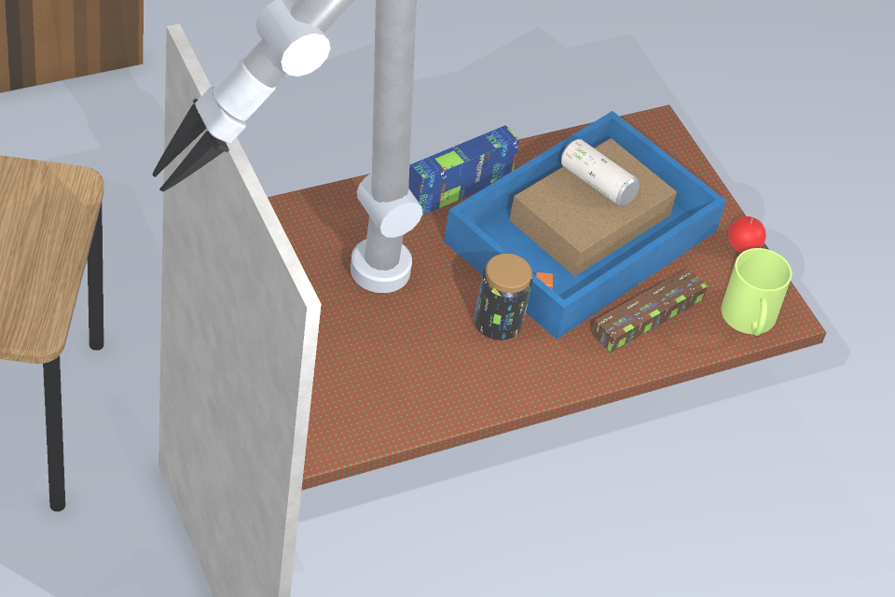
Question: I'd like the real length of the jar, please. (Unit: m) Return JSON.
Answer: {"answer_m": 0.14}

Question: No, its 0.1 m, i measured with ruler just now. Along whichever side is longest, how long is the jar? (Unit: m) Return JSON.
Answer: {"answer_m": 0.1}

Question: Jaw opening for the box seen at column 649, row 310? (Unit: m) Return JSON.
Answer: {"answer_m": 0.04}

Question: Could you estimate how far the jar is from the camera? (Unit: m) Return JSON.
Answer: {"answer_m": 2.28}

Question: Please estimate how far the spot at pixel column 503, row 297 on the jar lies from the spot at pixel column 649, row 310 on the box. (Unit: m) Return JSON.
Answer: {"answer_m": 0.19}

